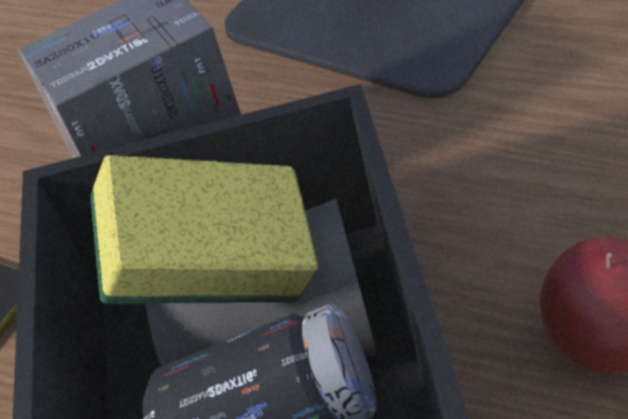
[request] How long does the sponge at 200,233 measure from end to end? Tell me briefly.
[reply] 107 mm end to end.
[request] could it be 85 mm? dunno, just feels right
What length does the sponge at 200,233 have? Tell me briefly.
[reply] It measures roughly 107 mm.
